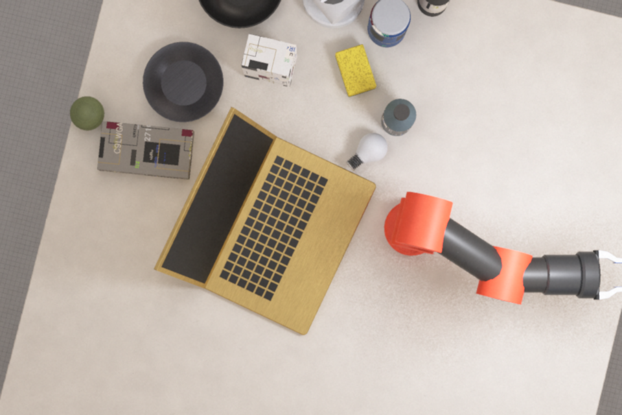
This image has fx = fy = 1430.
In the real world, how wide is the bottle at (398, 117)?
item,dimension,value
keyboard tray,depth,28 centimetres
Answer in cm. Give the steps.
Distance ~ 269.0 cm
Edge pixels: (384, 110), (412, 124)
Apparent size = sqrt((412 - 384)**2 + (124 - 110)**2) = 31 px
Real size = distance * apparent size / focal length = 269.0 * 31 / 1430 = 5.8 cm
